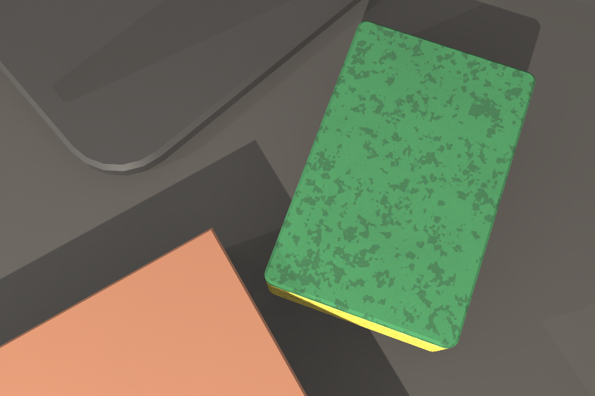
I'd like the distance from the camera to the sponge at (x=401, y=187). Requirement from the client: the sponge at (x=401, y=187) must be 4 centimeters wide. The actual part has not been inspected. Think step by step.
Physical span ≈ 6.8 cm
Opposite edges: (309, 155), (494, 217)
Apparent span = sqrt((494 - 309)^2 + (217 - 155)^2) = 195 px
Focal length ≈ 690 px
Distance = focal length * physical span / apparent span = 690 * 6.8 / 195 = 24.1 cm
